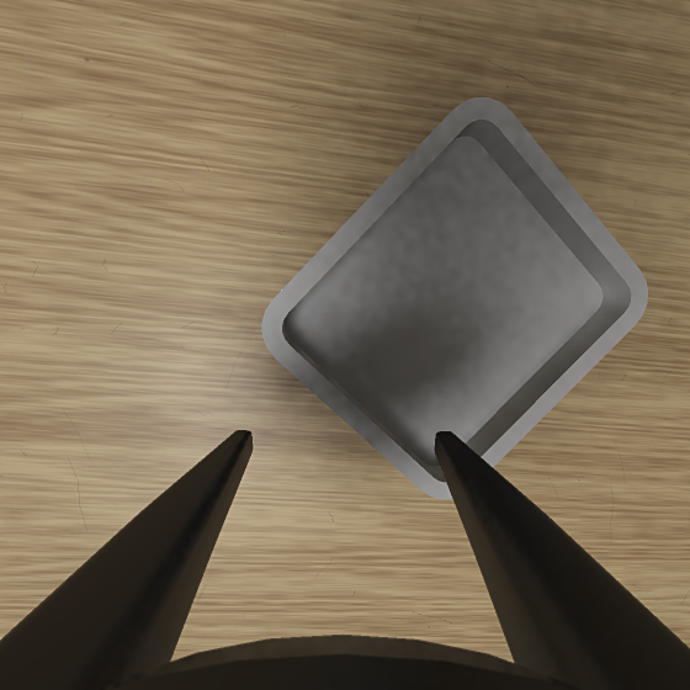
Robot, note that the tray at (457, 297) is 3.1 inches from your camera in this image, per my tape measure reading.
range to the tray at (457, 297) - 3.1 inches.
